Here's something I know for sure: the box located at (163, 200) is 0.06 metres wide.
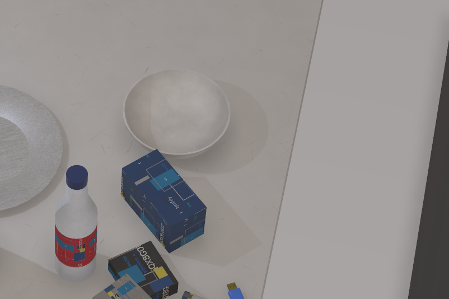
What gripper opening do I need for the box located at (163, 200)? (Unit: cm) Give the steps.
Physical span ≈ 6.0 cm, as given
There's nothing to calculate: the width is 6.0 cm.
